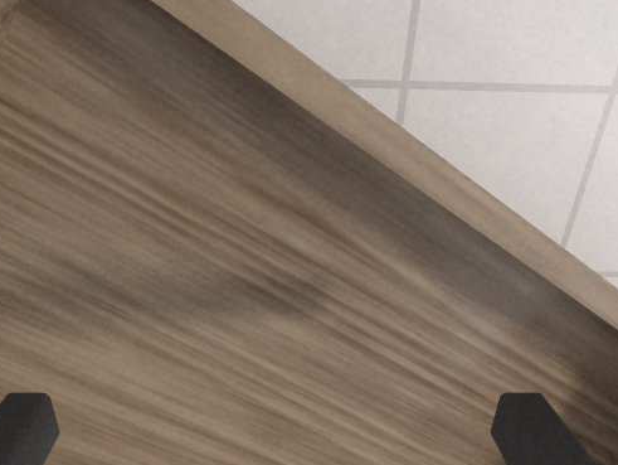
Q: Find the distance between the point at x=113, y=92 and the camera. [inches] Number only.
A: 4.5
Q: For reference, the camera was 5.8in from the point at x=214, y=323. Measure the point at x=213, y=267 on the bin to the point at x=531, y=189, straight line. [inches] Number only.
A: 3.9
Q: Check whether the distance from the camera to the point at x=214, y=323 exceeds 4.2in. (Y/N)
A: Y
